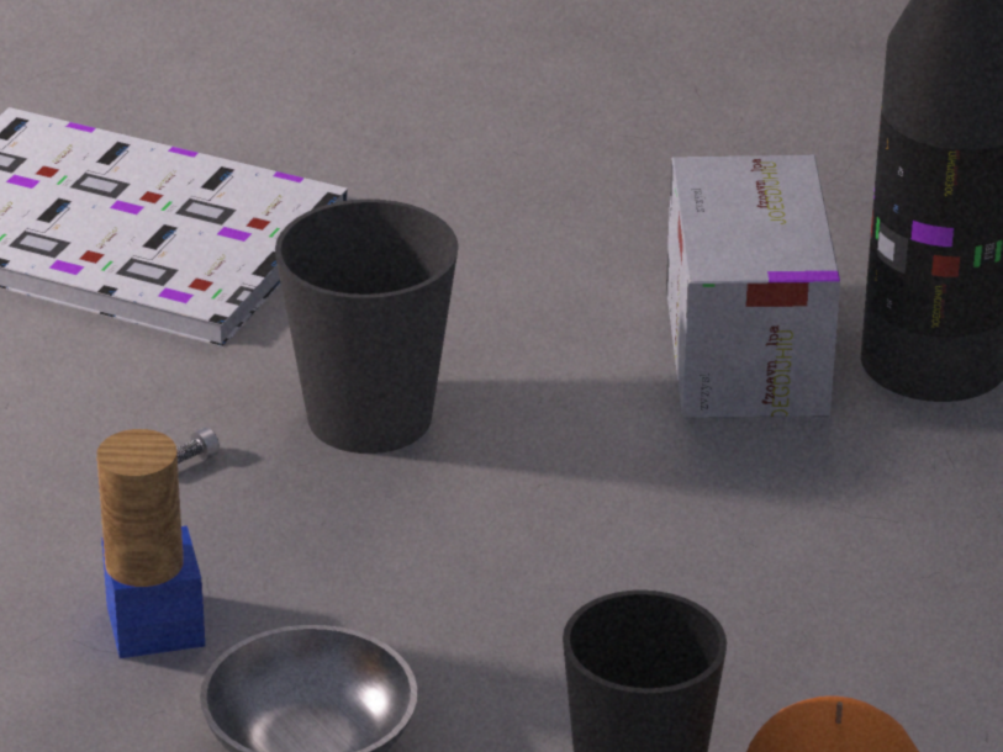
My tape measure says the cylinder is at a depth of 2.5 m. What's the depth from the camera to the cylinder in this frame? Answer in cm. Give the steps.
Depth = 250.0 cm (from the question)
Answer: 250.0 cm
